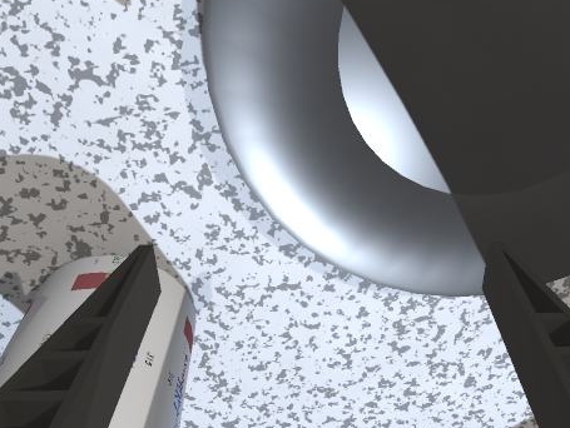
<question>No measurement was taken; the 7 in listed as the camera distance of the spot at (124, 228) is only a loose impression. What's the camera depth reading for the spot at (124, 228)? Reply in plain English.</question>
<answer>The z-distance from the camera to the spot at (124, 228) is 9.8 in.</answer>
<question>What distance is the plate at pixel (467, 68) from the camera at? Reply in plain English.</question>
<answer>The distance from the camera to the plate at pixel (467, 68) is 8.3 in.</answer>
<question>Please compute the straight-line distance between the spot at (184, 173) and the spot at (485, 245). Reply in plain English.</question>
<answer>The direct distance between the spot at (184, 173) and the spot at (485, 245) works out to 5.5 in.</answer>
